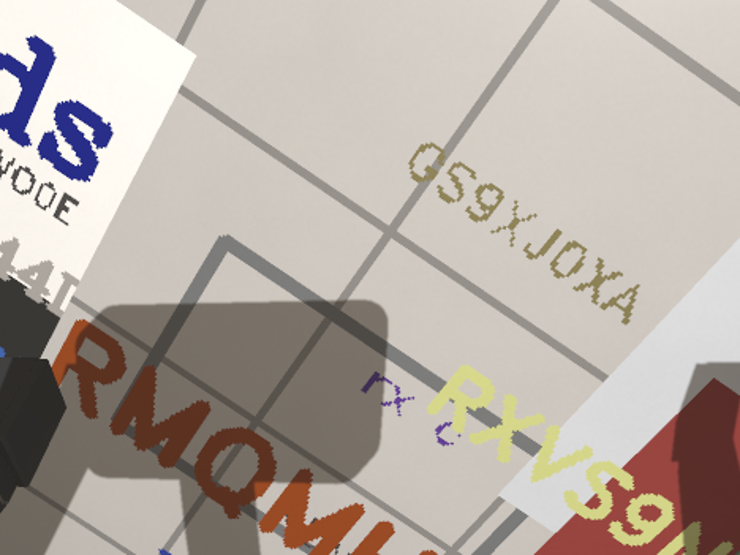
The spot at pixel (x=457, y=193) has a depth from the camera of 4.3 inches.
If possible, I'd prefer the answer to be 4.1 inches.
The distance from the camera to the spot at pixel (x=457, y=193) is 4.3 inches.
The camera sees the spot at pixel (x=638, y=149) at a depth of 4.1 inches.
